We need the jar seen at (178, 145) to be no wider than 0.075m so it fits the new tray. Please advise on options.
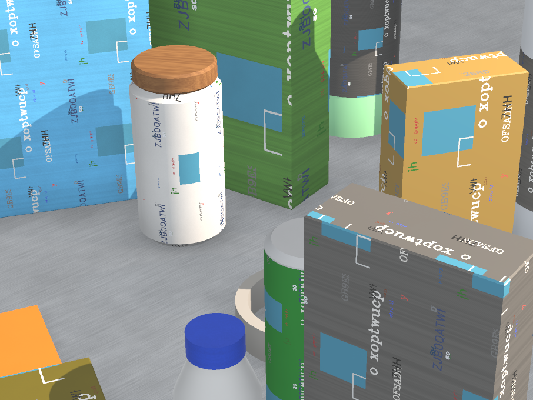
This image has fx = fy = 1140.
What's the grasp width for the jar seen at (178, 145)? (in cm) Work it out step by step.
Depth: about 84.2 cm
Edge pixels: (133, 147), (223, 144)
Size in the image = sqrt((223 - 133)^2 + (147 - 144)^2) = 90 px
Physical size = depth * size in the image / focal length = 84.2 * 90 / 1140 = 6.6 cm
